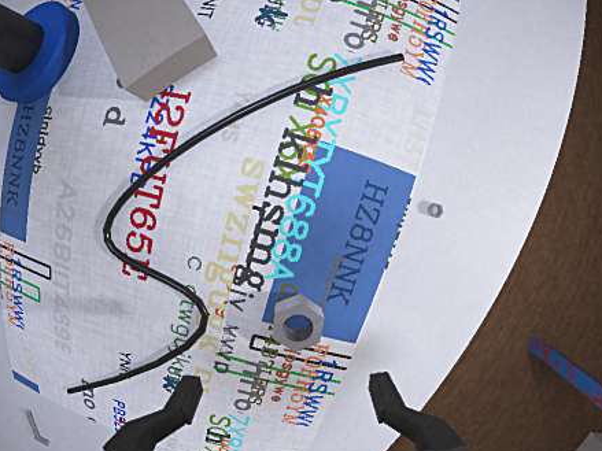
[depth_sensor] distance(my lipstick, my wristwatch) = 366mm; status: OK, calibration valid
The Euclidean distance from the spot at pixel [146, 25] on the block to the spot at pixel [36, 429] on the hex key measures 434mm.
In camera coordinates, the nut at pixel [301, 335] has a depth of 200mm.
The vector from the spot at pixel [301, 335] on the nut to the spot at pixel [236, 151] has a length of 130mm.
